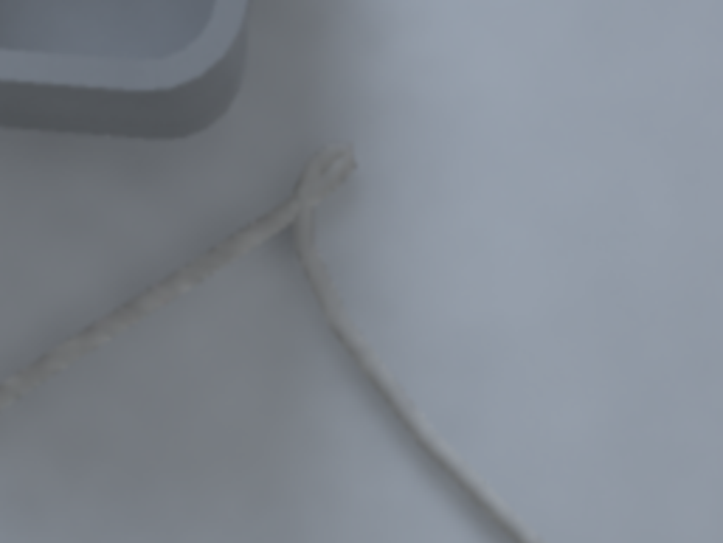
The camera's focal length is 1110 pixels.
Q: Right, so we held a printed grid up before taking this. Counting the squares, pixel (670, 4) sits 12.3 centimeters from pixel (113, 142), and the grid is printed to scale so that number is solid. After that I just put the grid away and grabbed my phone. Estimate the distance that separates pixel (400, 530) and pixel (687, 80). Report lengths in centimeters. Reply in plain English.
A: The distance from pixel (400, 530) to pixel (687, 80) is 11.4 centimeters.
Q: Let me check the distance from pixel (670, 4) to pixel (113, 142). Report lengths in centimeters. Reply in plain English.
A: The straight-line distance between pixel (670, 4) and pixel (113, 142) is 12.3 centimeters.
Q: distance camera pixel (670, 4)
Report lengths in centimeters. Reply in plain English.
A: Measured from the camera, pixel (670, 4) is 25.2 centimeters away.
